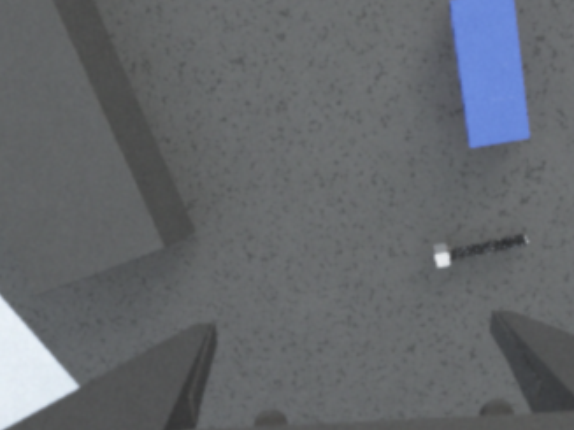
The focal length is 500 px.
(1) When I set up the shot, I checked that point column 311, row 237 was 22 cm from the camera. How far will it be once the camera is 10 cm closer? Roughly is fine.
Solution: 12 cm.
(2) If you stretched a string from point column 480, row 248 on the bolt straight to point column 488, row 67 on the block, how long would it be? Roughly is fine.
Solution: Roughly 7 cm.
